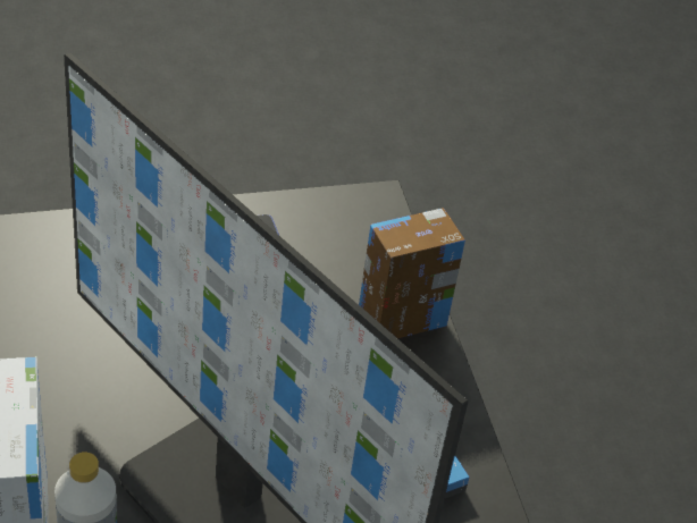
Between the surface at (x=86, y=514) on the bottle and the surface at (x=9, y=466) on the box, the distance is 0.13 m.
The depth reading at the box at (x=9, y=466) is 1.37 m.
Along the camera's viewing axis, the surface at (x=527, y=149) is 3.3 m out.
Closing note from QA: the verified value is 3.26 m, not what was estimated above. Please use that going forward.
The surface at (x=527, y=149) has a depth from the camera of 3.26 m.
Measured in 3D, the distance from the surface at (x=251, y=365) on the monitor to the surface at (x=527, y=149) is 1.96 m.
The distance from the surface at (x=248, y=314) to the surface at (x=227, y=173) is 1.77 m.
